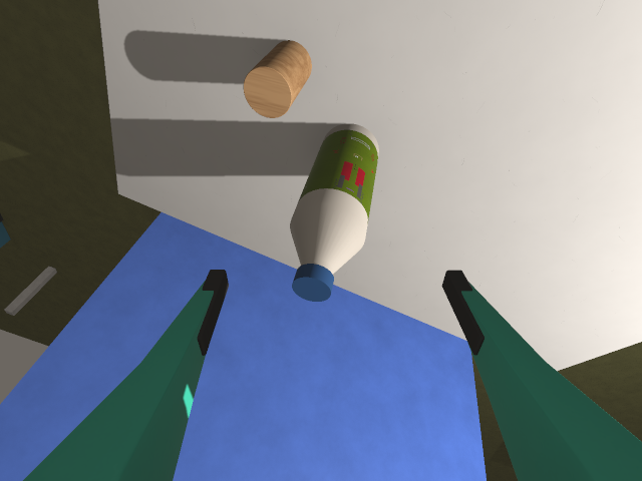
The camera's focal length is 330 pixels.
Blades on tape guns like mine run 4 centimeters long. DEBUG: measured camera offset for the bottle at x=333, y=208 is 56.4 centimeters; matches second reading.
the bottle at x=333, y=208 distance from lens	56.4 centimeters.
